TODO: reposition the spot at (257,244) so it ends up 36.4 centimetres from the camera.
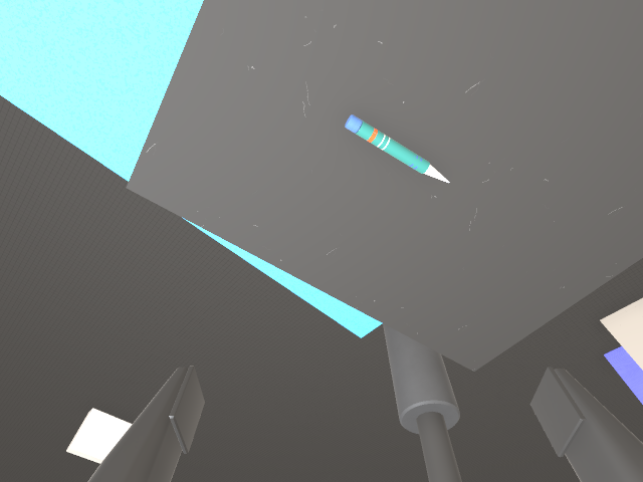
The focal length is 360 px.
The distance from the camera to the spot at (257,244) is 38.9 centimetres.
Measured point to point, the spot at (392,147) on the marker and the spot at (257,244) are 17.5 centimetres apart.
